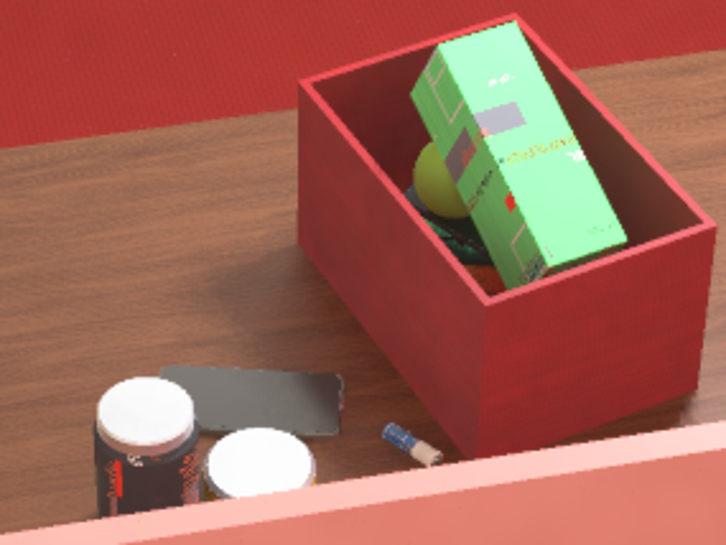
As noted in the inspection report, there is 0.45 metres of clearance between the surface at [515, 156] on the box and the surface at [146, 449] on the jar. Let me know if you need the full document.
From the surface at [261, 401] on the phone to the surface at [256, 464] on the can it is 0.13 metres.
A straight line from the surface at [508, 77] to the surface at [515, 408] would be 0.31 metres long.
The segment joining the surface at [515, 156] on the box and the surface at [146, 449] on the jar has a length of 0.45 metres.
